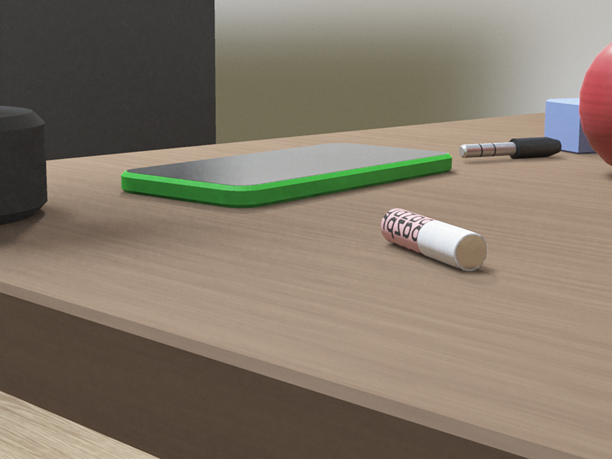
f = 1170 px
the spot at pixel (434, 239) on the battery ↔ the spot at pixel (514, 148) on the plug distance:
0.25m
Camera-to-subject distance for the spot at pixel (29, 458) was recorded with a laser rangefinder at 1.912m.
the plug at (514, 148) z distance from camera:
0.59m
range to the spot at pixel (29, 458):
1.912m
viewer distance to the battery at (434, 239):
0.339m
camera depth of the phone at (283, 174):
0.468m
